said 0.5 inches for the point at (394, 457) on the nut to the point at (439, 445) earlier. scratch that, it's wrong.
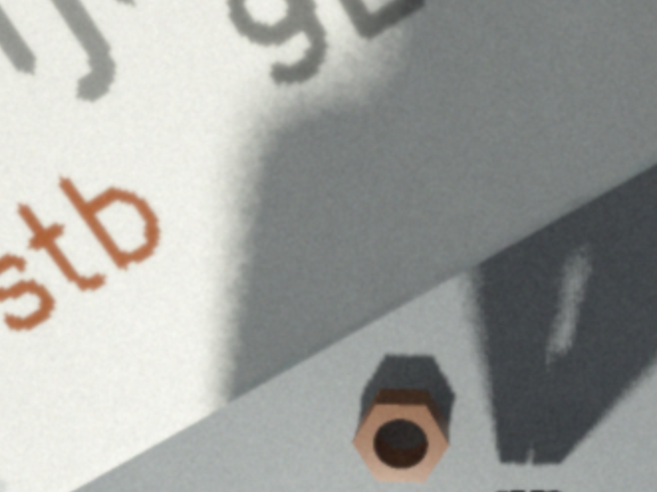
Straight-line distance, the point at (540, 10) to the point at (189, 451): 3.8 inches.
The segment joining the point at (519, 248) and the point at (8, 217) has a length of 2.8 inches.
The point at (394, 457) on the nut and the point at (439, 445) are 0.4 inches apart.
